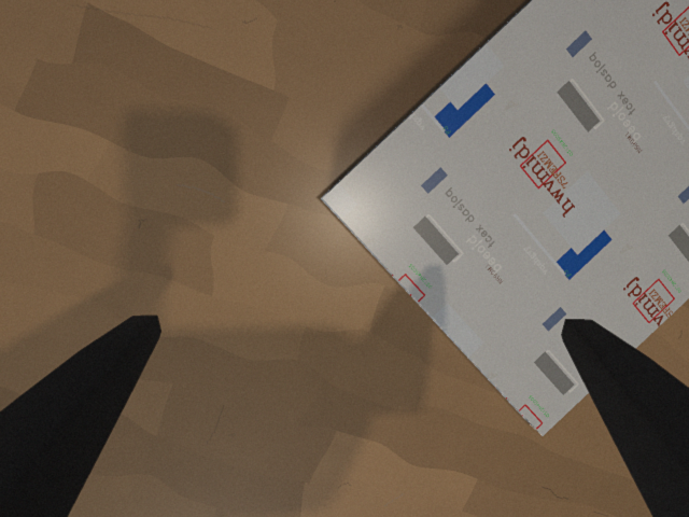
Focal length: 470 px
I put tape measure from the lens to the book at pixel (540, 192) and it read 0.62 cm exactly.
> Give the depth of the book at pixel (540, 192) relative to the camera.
Roughly 21.8 cm. The 0.62 cm figure must have the wrong number or unit.
